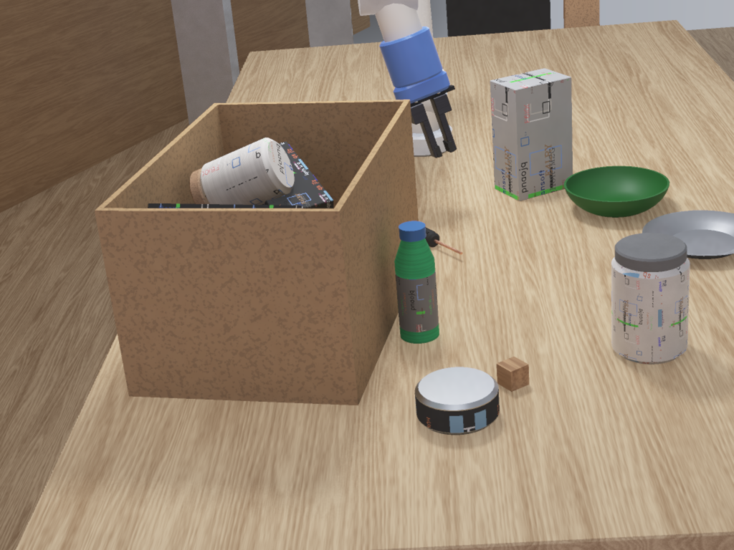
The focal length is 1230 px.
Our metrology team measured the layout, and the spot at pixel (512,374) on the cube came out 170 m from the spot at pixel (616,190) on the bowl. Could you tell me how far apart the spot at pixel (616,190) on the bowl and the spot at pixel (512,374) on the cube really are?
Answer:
I think there's been a mix-up: it looks like 0.58 m, not 170 m.
